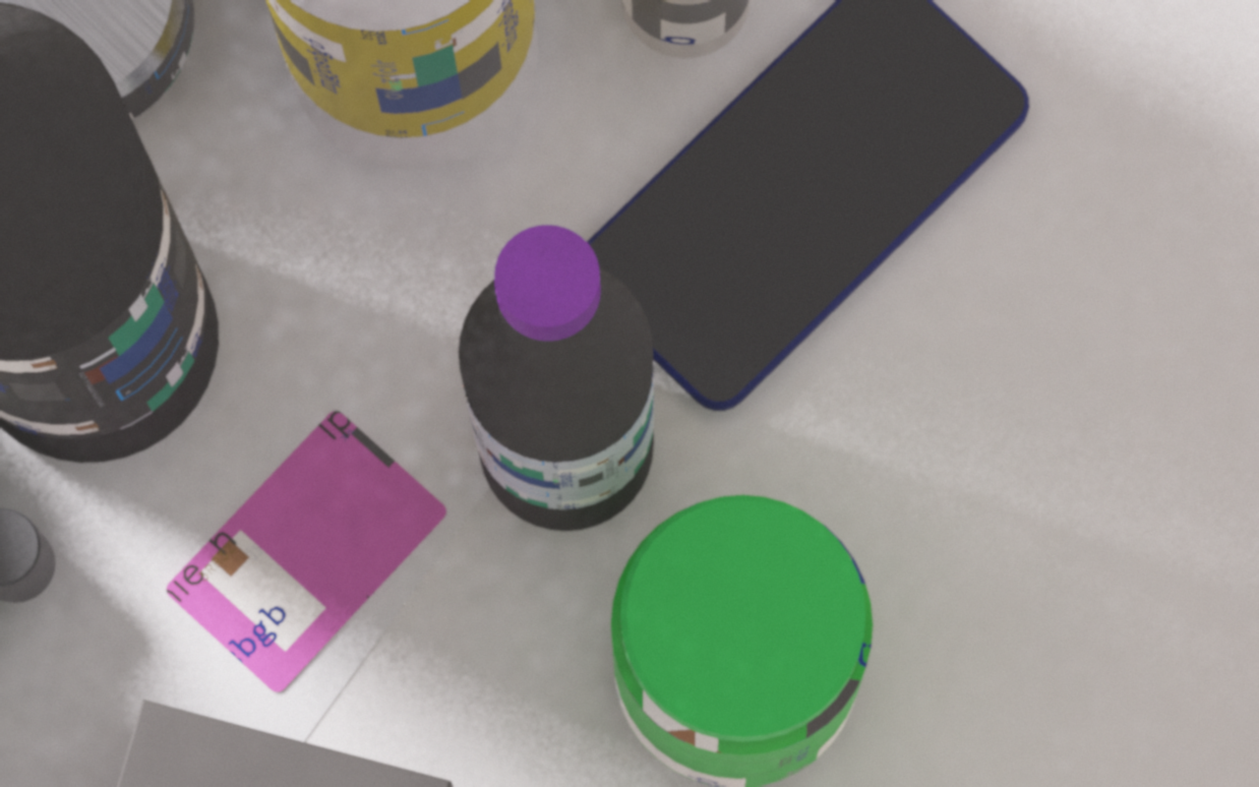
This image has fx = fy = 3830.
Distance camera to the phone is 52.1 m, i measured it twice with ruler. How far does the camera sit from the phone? About 52.1 inches, going by the photo. Is 52.1 m a typo?
